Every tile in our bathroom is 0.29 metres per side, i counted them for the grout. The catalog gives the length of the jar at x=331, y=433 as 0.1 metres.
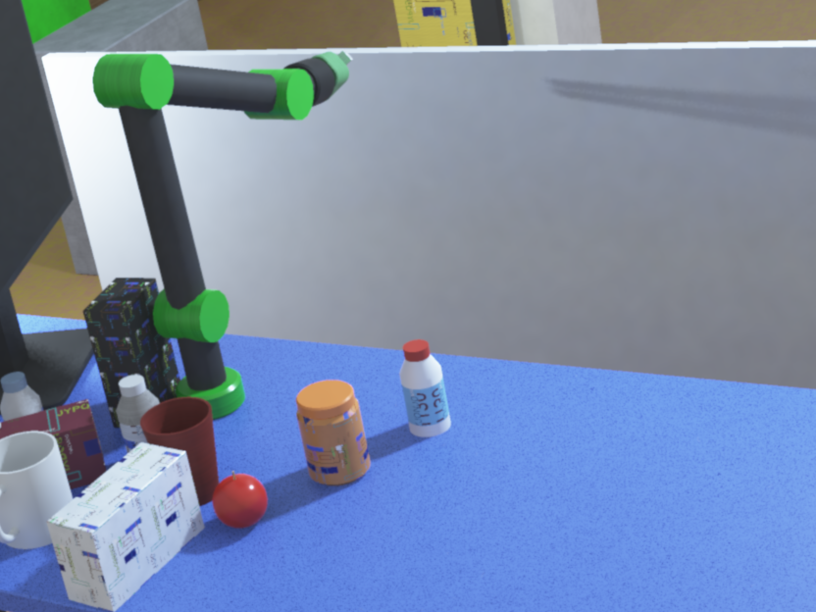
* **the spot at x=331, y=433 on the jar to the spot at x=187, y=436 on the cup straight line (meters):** 0.14
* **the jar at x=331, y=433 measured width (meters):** 0.06
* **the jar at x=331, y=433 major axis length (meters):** 0.1
